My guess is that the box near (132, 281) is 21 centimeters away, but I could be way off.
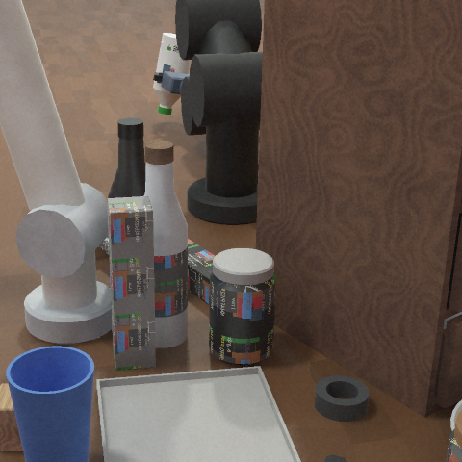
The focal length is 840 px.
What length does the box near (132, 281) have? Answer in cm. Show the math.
Depth ~ 88.5 cm
Opposite edges: (129, 198), (136, 368)
Apparent size = sqrt((136 - 129)**2 + (368 - 198)**2) = 170 px
Actual size = depth * apparent size / focal length = 88.5 * 170 / 840 = 17.9 cm
